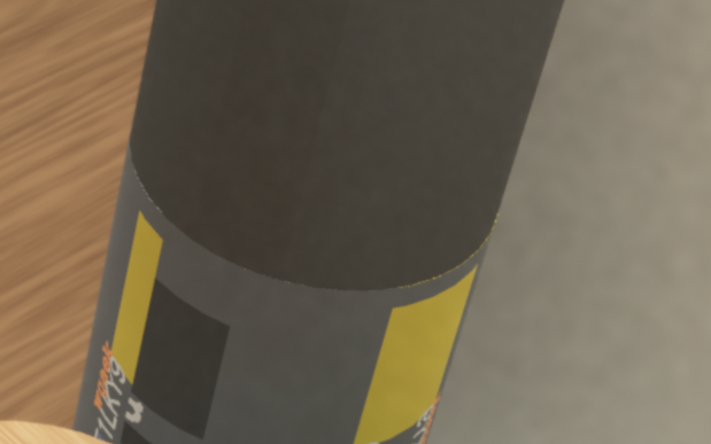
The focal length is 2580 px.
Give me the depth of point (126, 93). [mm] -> Around 2113 millimetres
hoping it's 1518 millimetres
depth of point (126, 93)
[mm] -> Around 2113 millimetres
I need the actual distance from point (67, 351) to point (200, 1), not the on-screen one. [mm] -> Around 1339 millimetres
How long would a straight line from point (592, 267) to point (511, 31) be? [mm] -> Around 138 millimetres
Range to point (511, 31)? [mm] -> Around 538 millimetres
